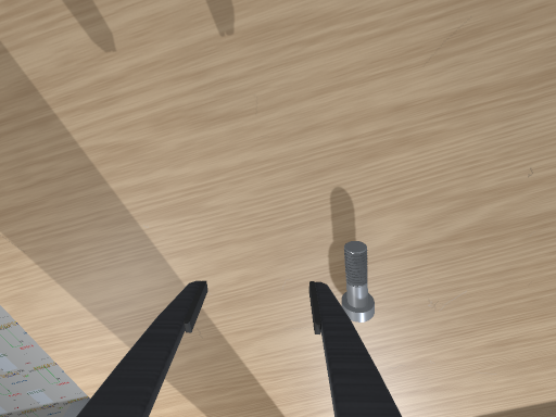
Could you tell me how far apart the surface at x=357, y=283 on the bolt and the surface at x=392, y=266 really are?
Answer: 1.1 inches.
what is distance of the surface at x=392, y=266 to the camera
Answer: 6 inches.
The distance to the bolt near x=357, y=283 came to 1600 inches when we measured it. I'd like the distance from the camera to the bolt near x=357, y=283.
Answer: That 1600 inches doesn't fit this picture. I'd estimate 5.4 inches.
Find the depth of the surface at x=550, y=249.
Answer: 5.9 inches.
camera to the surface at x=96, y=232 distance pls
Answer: 5.4 inches.
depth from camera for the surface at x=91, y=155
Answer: 4.8 inches.
